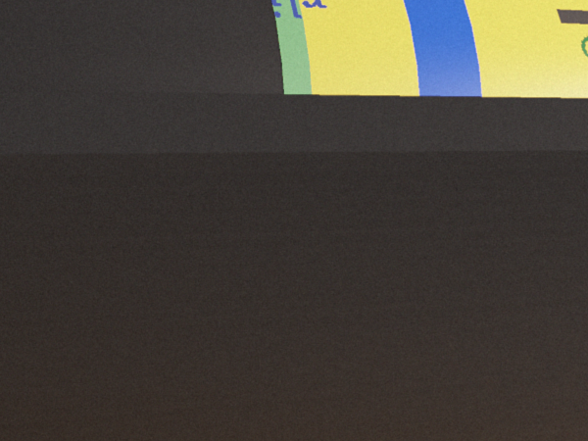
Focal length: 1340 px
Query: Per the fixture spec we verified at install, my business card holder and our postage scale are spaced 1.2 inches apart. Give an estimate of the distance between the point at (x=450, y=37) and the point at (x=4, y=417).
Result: 4 inches.
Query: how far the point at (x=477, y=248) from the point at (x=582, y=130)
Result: 0.9 inches.
